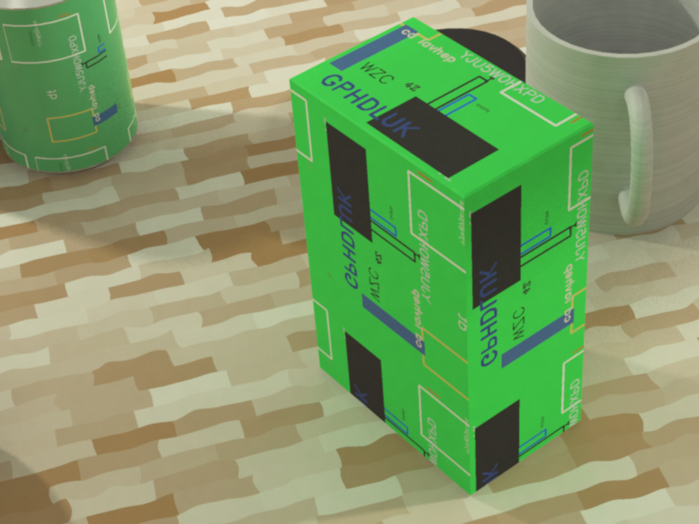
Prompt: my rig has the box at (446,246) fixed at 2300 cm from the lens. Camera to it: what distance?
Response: I think there's been a mix-up: it looks like 58.5 cm, not 2300 cm.

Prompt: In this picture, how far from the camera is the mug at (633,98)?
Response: 71.6 cm from the camera.

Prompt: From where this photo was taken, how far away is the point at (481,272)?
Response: Around 58.9 cm.

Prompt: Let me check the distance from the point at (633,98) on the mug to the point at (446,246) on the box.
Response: Around 17.4 cm.

